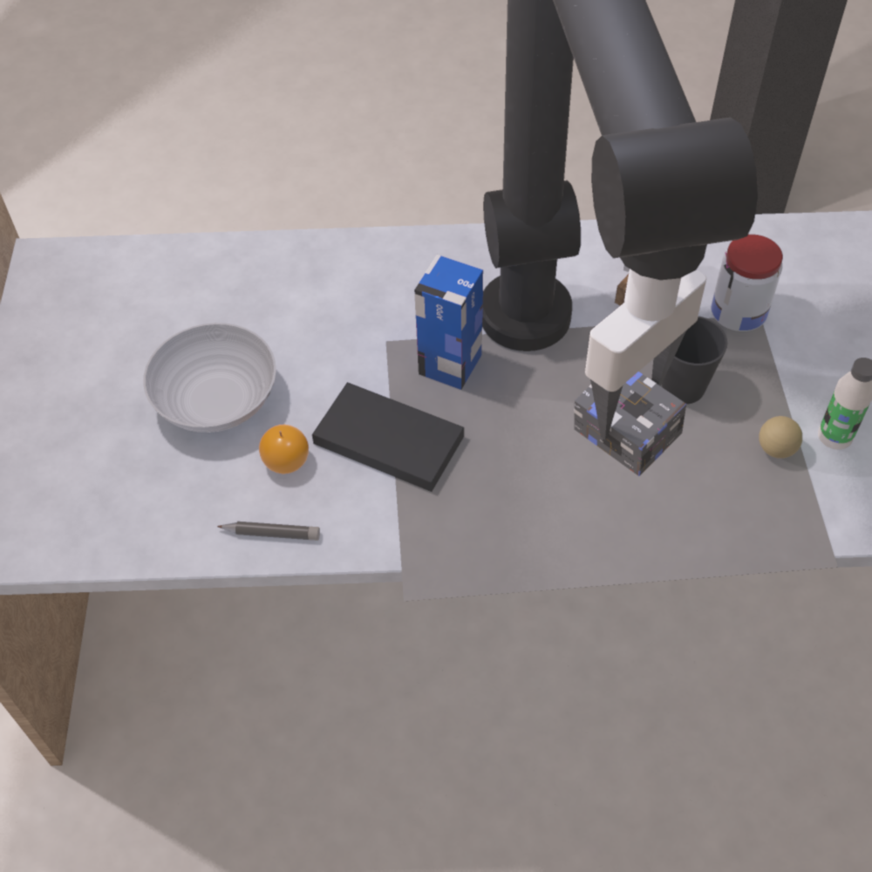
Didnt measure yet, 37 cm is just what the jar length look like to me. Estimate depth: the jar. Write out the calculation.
True span ≈ 14.0 cm
Edge pixels: (732, 328), (761, 235)
Apparent span = √((761 − 732)² + (328 − 235)²) = 97 px
Focal length ≈ 1200 px
Distance from the camera = focal length × true span / apparent span = 1200 × 14.0 / 97 = 173.2 cm
